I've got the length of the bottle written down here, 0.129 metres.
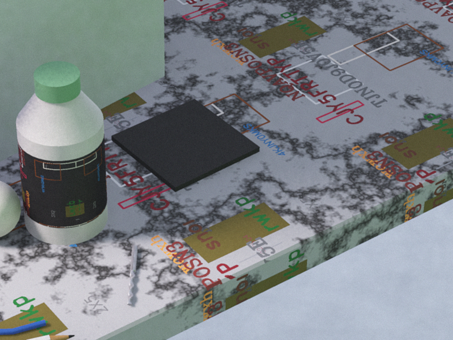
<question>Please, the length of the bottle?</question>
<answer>0.129 metres.</answer>
